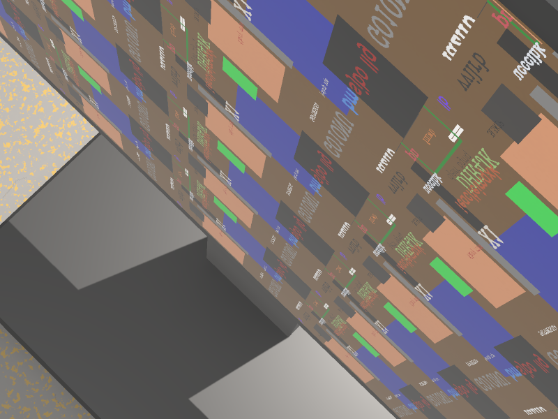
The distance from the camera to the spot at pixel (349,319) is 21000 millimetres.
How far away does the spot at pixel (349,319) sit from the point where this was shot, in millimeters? Roughly 358 millimetres. The 21000 millimetres figure must have the wrong number or unit.
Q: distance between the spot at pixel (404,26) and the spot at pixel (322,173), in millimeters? 92 millimetres.
